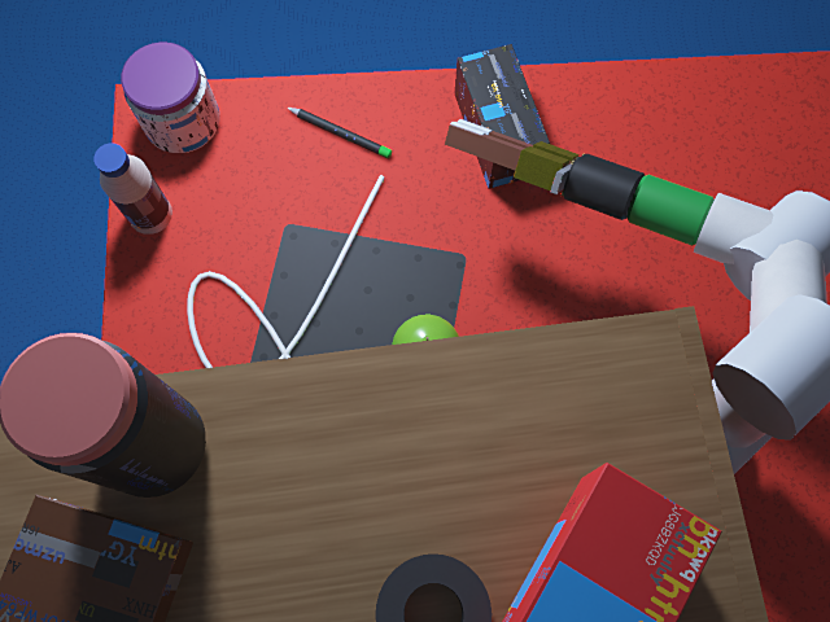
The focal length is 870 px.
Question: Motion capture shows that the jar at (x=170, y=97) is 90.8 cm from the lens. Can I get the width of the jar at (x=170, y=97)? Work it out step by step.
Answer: Distance = 90.8 cm (from the question)
Opposite edges: (136, 115), (206, 79)
Span in the image = sqrt((206 - 136)^2 + (115 - 79)^2) = 79 px
Physical span = distance * span in the image / focal length = 90.8 * 79 / 870 = 8.2 cm
